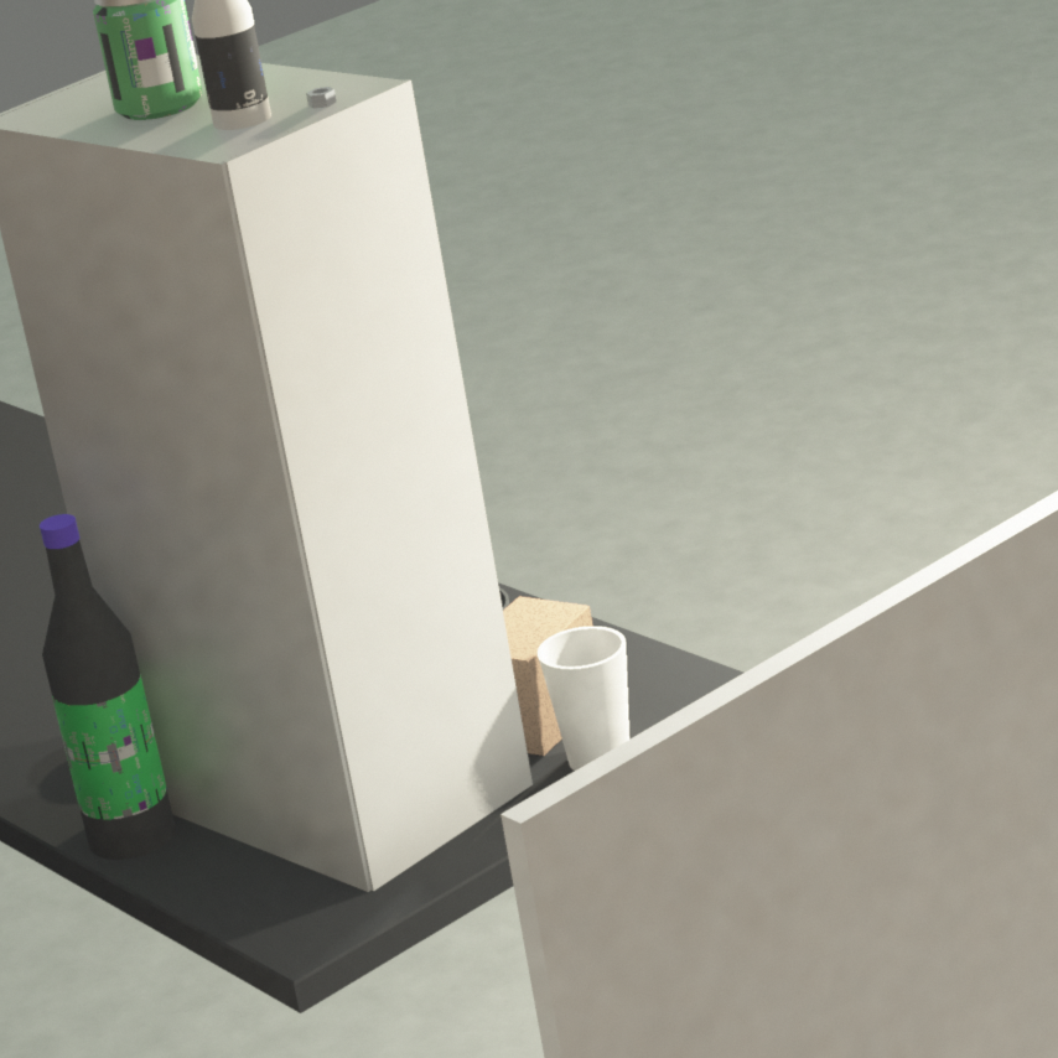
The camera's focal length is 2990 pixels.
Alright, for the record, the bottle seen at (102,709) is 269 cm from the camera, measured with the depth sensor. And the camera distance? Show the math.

Distance ≈ 269.0 cm, as given
No estimate is needed, so the answer is 269.0 cm.
